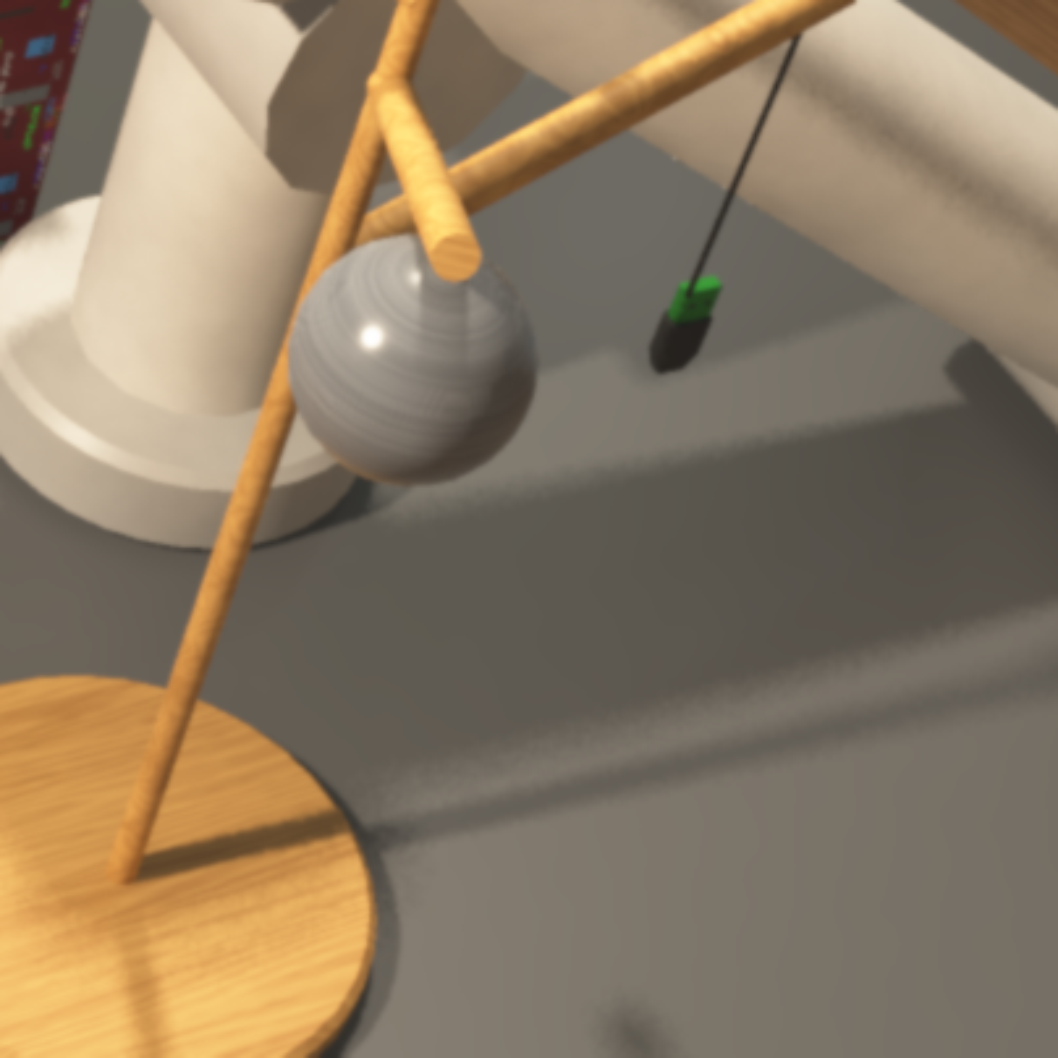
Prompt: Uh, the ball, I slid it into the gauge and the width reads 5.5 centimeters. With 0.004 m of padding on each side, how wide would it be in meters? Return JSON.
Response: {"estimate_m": 0.063}

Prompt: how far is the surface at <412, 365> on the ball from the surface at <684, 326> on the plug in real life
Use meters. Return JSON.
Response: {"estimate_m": 0.265}

